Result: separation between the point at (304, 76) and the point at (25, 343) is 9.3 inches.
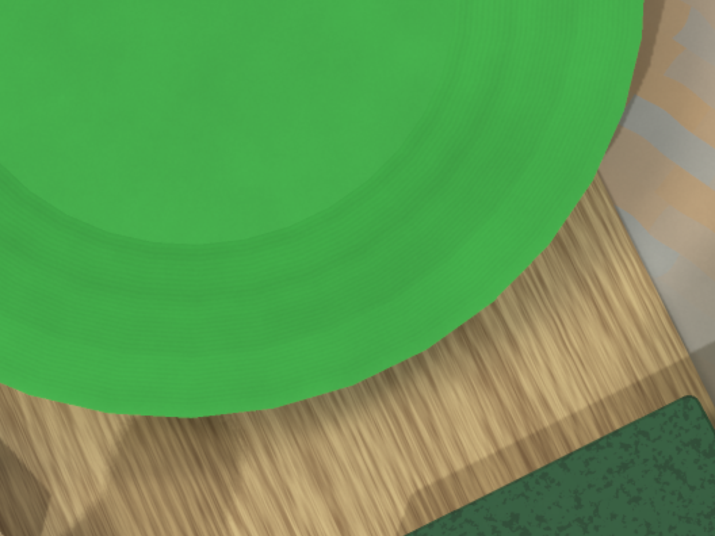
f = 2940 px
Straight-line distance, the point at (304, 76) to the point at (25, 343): 9.3 inches.
